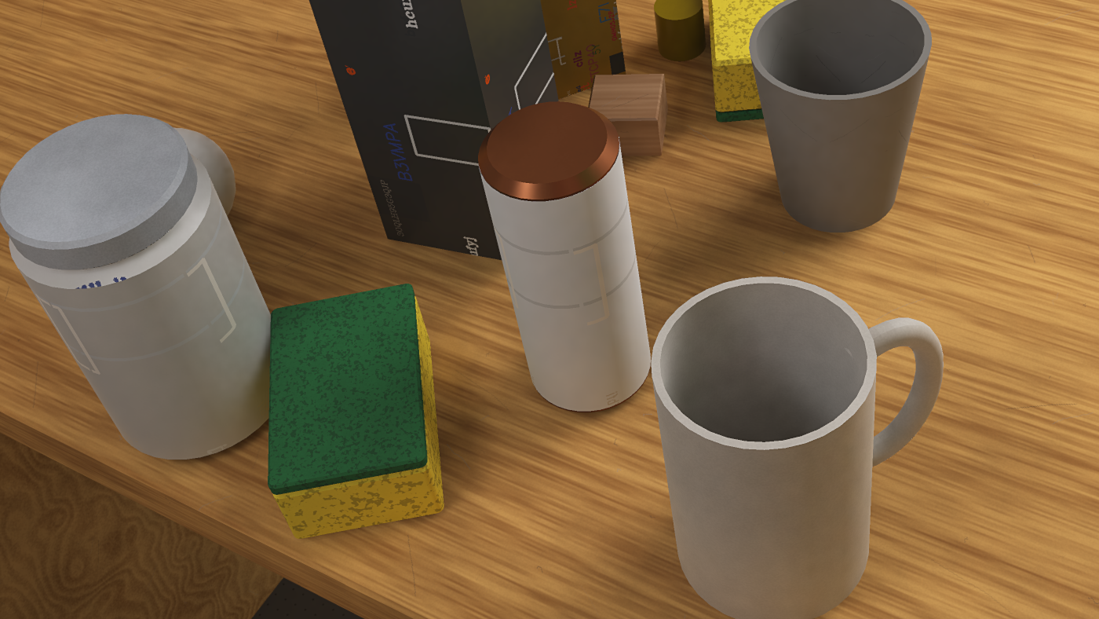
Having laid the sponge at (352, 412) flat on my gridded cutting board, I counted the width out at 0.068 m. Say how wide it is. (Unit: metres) 0.068 m
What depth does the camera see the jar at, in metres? 0.529 m
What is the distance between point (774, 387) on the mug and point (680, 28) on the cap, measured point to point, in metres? 0.268 m
